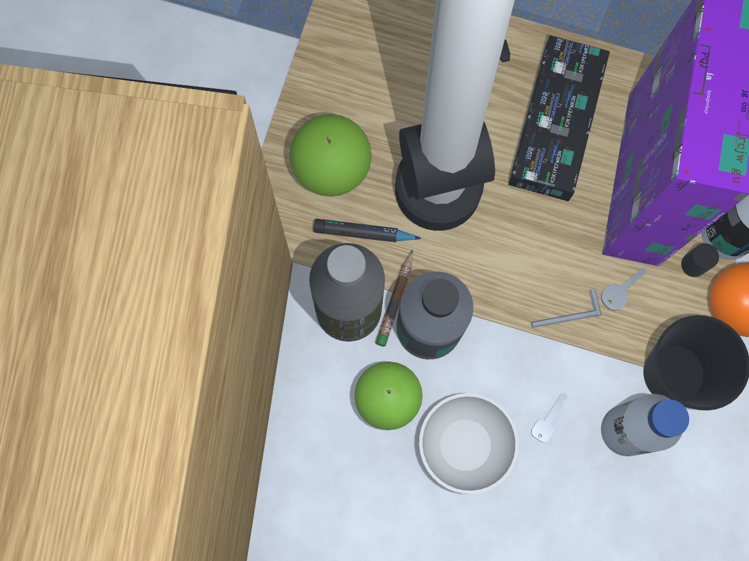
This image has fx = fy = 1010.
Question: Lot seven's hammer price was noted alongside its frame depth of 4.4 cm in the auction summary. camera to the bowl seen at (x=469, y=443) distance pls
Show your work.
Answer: Real size ≈ 9.0 cm
Edge pixels: (419, 443), (518, 443)
Size in the image = 518 - 419 = 99 px
Distance from the camera = focal length · real size / size in the image = 1010 · 9.0 / 99 = 91.8 cm
